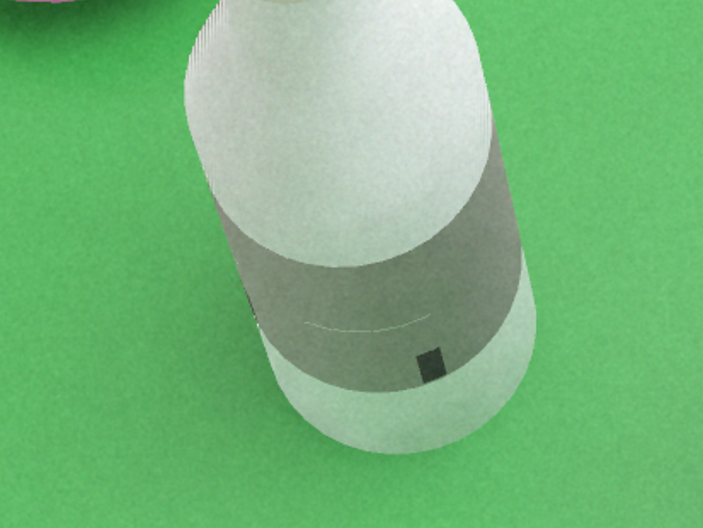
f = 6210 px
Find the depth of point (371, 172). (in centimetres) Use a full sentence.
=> Point (371, 172) sits 123 cm from the camera.
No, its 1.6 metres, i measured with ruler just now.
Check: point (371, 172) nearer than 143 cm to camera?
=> nope
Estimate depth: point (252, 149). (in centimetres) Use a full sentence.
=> Seen from the camera, point (252, 149) lies at a depth of 160 cm.
